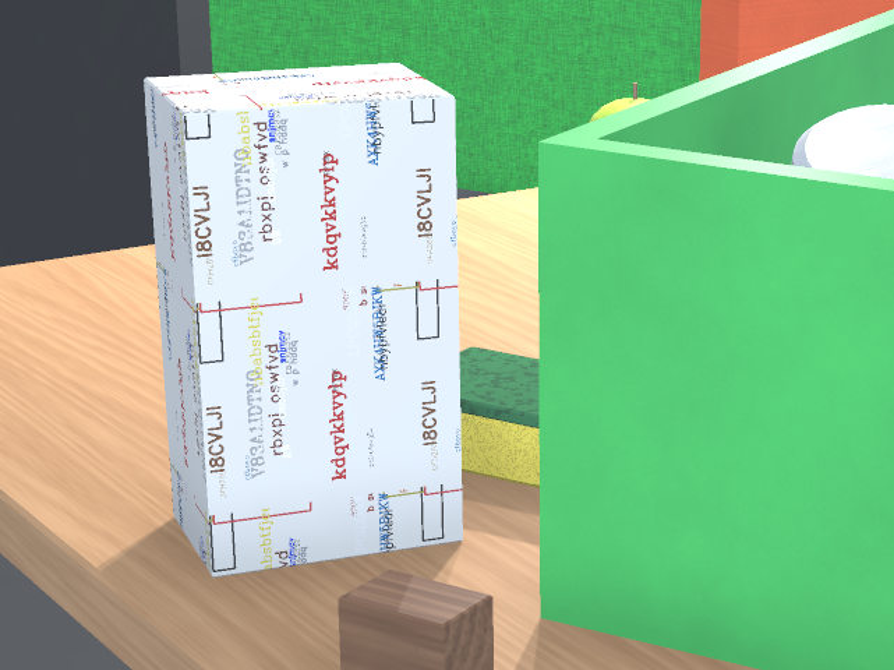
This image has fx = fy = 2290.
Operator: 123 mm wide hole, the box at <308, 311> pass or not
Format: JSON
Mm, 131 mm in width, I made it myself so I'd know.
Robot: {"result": false}
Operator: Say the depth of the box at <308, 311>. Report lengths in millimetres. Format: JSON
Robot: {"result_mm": 962}
